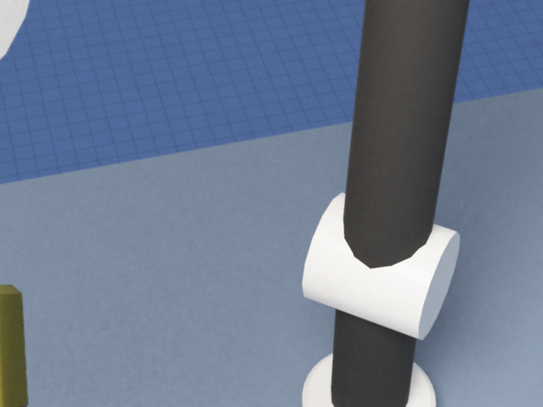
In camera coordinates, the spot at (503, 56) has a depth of 2.537 meters.
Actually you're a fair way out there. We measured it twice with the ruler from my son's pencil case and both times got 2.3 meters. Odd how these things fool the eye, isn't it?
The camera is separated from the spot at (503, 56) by 2.3 meters.
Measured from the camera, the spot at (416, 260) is 0.762 meters away.
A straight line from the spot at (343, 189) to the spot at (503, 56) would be 1.298 meters long.
